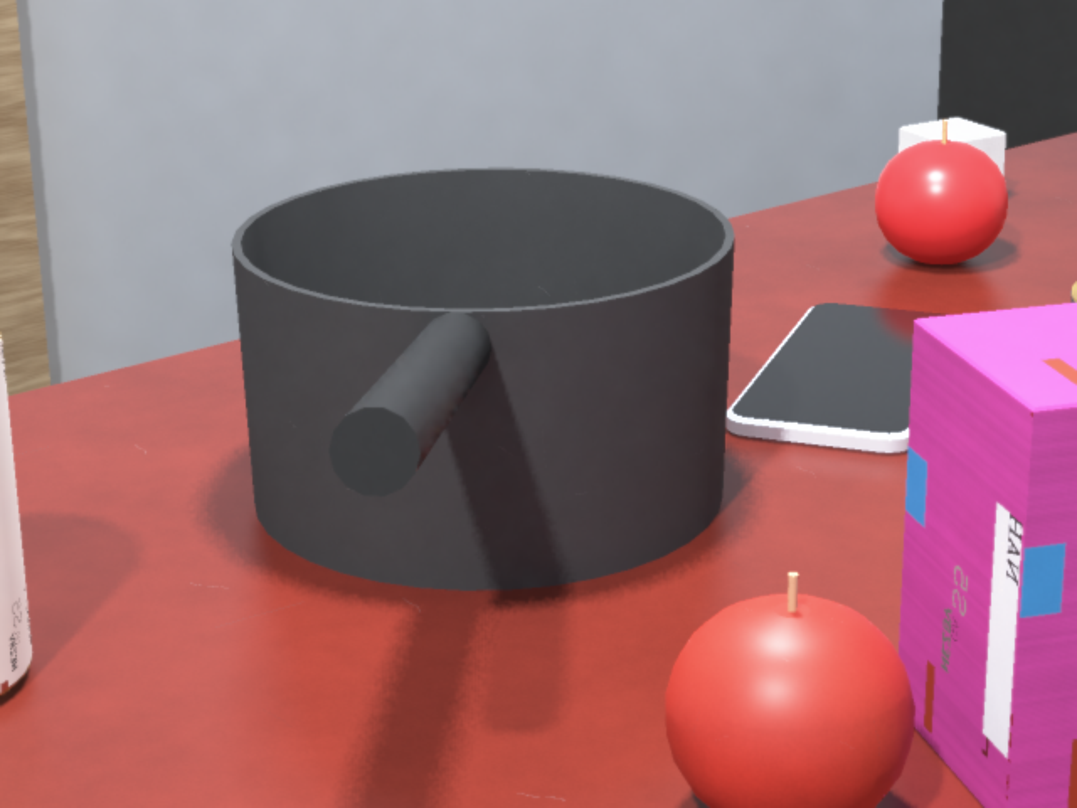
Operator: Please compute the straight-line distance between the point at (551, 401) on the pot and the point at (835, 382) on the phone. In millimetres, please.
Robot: 206 millimeters
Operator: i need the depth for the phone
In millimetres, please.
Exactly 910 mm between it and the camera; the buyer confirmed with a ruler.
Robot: 910 millimeters
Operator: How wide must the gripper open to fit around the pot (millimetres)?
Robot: 161 millimeters
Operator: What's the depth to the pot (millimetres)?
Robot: 736 millimeters
